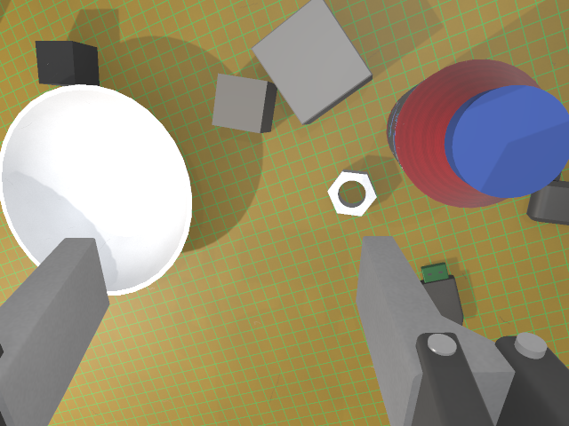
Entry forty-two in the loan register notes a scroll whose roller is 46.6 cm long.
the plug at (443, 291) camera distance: 26.9 cm
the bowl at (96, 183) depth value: 30.2 cm
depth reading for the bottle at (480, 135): 11.7 cm
